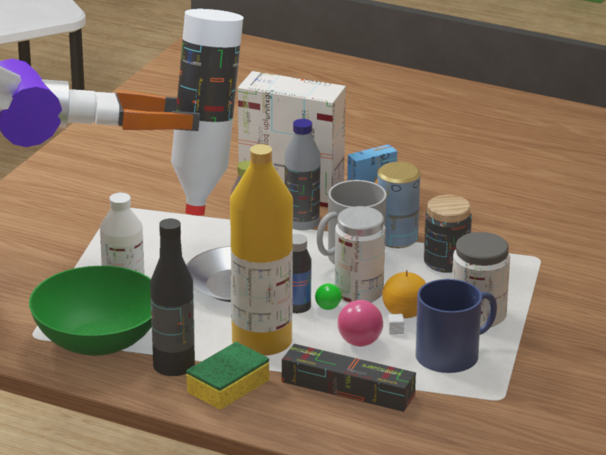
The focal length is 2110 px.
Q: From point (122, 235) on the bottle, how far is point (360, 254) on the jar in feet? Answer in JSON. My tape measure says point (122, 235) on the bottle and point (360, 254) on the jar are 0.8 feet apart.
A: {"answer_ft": 0.8}
